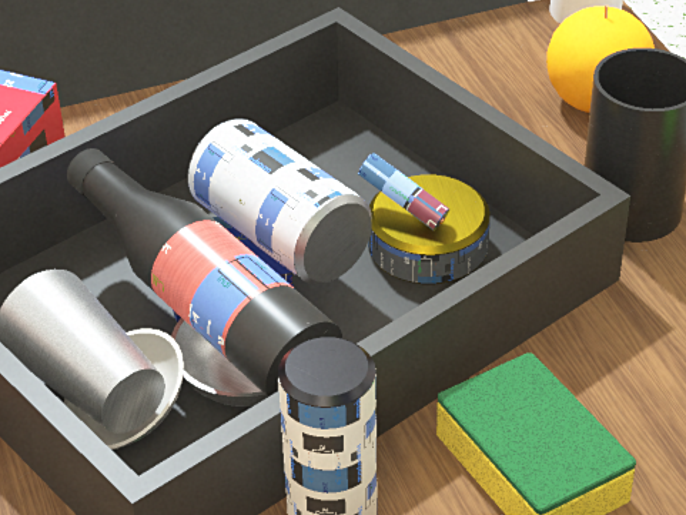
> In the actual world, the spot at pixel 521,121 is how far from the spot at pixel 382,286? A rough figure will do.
9 inches.
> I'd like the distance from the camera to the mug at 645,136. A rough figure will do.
43 inches.
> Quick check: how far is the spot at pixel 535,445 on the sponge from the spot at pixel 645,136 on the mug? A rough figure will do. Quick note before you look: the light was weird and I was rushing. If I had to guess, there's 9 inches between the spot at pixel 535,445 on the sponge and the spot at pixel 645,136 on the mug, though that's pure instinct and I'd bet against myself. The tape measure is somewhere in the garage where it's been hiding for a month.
10 inches.
